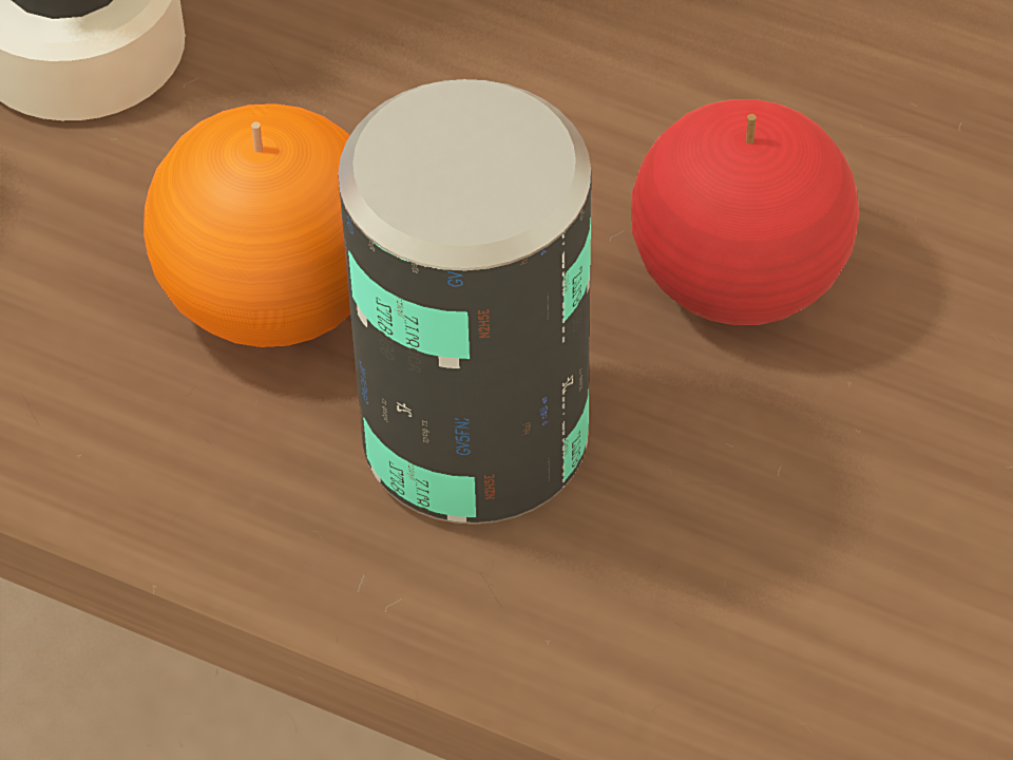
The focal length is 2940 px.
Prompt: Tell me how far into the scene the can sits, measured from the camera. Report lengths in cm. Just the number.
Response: 76

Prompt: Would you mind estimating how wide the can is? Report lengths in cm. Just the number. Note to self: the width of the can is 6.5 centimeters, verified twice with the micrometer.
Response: 6.5

